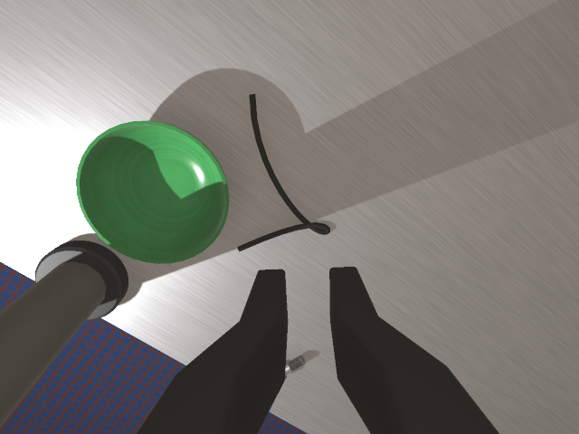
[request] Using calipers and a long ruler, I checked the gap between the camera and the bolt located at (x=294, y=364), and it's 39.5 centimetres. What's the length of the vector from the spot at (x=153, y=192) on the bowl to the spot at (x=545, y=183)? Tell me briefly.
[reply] It comes to 36.8 centimetres.
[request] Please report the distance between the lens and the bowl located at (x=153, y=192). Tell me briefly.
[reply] Depth: 33.7 centimetres.
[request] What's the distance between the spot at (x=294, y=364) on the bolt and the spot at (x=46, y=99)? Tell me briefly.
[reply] 34 centimetres
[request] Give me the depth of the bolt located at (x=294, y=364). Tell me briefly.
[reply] 39.5 centimetres, going by the figure you gave.
